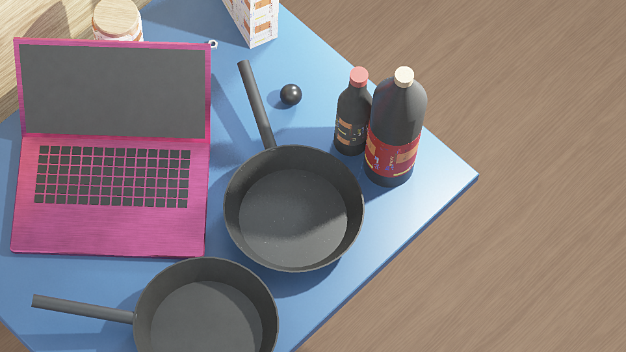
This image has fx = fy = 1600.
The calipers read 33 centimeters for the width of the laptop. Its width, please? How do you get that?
Actual size ~ 33.0 cm (as stated)
No estimate is needed, so the answer is 33.0 cm.
